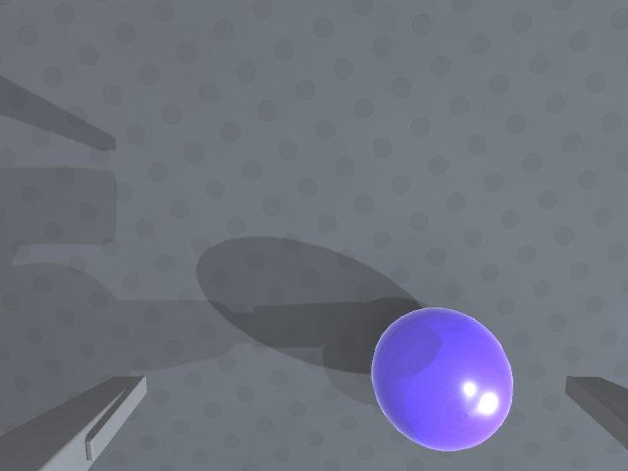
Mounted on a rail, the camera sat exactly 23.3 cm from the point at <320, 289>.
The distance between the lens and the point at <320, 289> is 23.3 cm.
